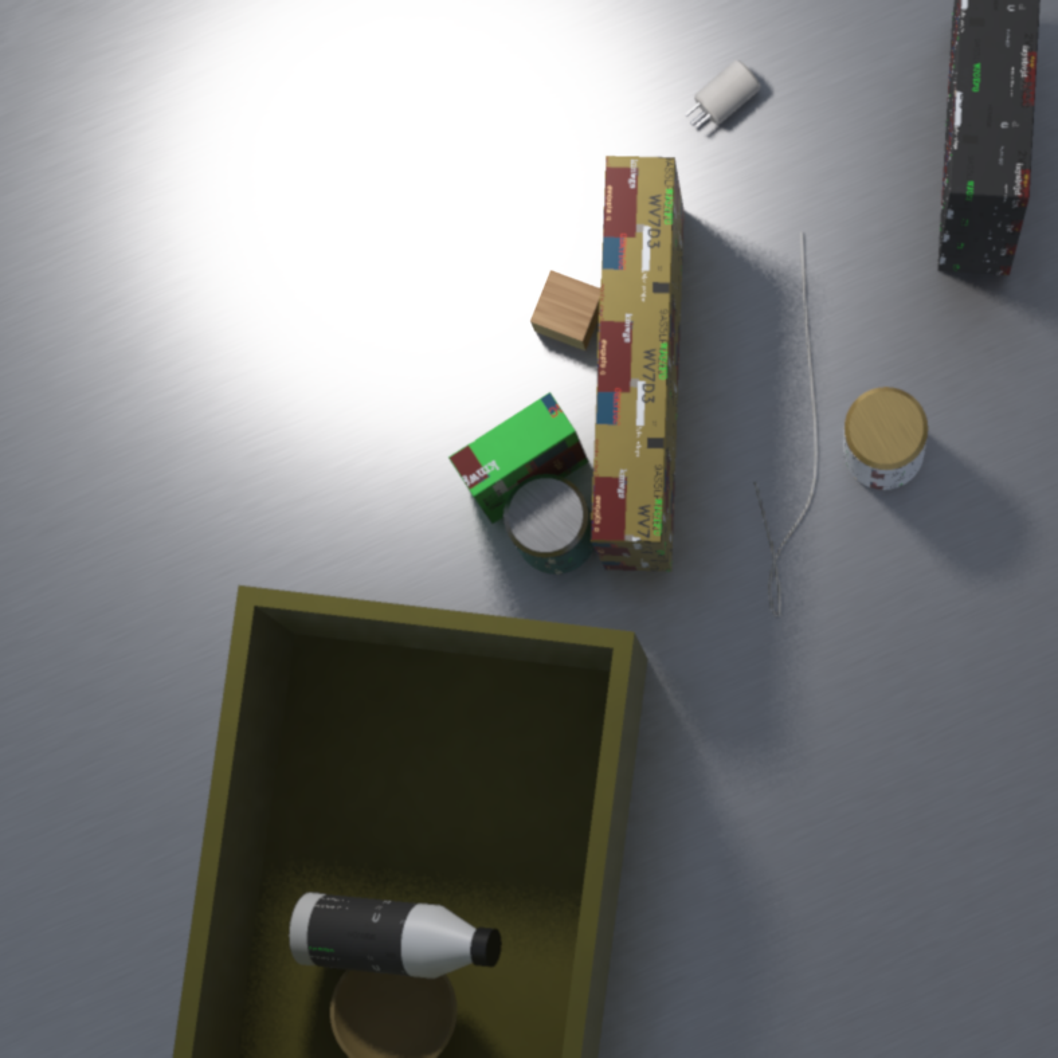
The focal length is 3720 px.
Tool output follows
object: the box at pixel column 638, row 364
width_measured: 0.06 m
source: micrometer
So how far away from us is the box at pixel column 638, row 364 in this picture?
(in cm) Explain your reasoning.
Actual size ≈ 6.0 cm, as given
Opposite edges: (598, 362), (678, 364)
Size in the image = sqrt((678 - 598)^2 + (364 - 362)^2) = 80 px
Distance from the camera = focal length * actual size / size in the image = 3720 * 6.0 / 80 = 279.0 cm
